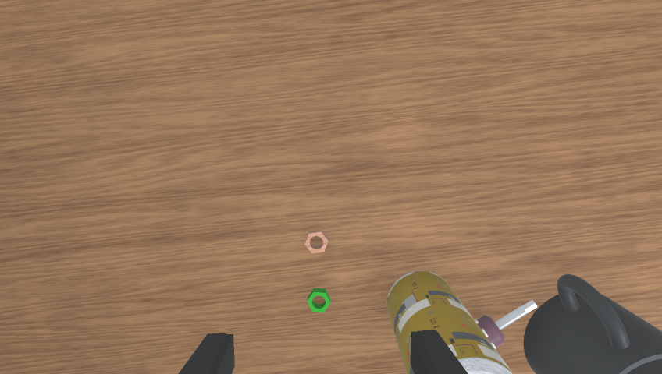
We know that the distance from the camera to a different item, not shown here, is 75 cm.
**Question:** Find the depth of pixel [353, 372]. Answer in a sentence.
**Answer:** The range from the camera to pixel [353, 372] is 34.9 cm.

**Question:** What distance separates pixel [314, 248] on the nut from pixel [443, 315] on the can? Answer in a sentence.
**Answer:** In the real scene, pixel [314, 248] on the nut and pixel [443, 315] on the can are separated by 11.3 cm, point to point.

